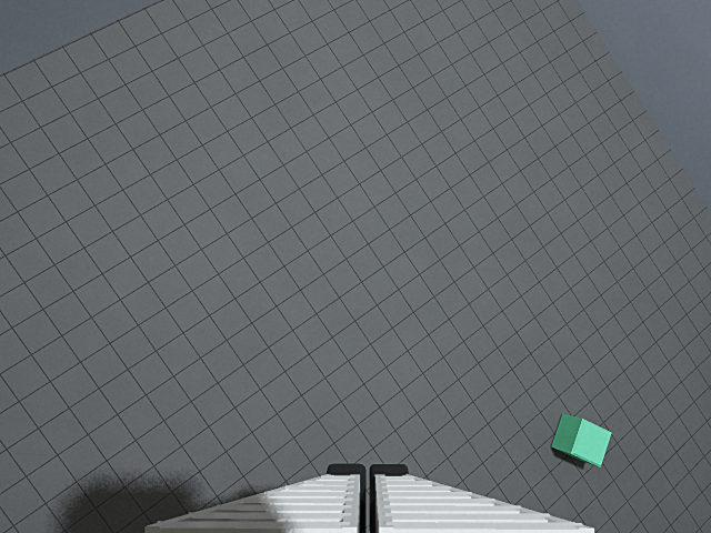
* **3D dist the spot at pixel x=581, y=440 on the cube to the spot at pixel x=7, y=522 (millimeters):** 358
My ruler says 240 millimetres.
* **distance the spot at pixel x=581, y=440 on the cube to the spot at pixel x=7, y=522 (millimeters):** 240
